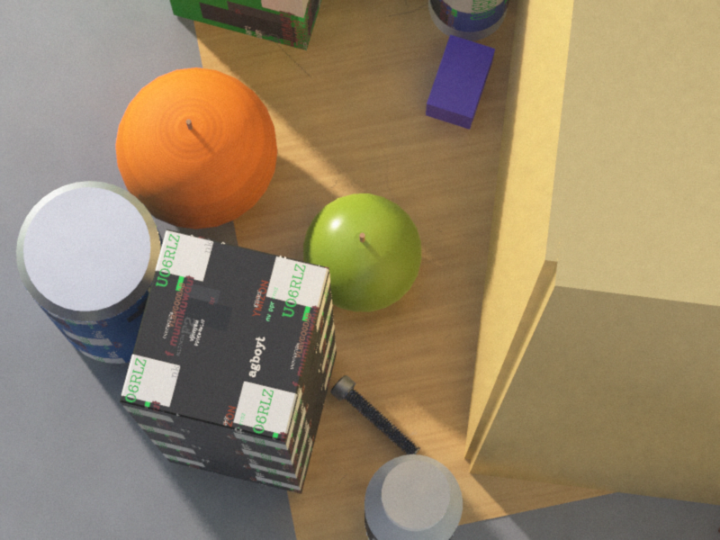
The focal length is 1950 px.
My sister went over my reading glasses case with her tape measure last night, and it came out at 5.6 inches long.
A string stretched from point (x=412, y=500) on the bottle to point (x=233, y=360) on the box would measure 4.5 inches.
